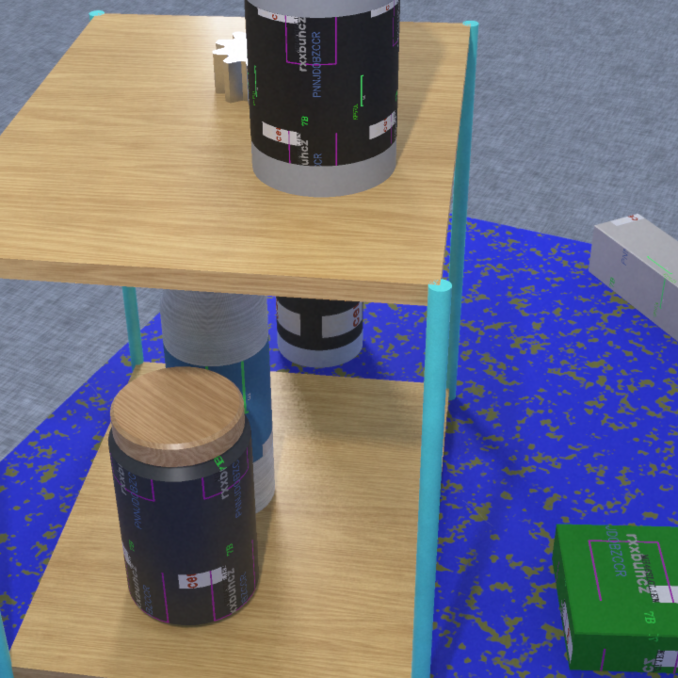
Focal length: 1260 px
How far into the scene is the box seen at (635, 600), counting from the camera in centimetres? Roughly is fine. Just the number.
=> 66
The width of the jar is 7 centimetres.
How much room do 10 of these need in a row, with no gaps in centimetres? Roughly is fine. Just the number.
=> 70
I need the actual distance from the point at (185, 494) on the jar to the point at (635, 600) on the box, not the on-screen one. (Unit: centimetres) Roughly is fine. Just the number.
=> 24
